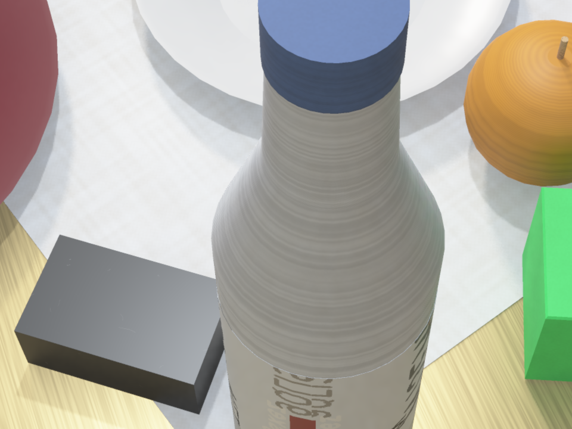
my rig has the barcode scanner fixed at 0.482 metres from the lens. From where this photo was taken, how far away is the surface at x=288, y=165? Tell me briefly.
Depth: 0.294 metres.
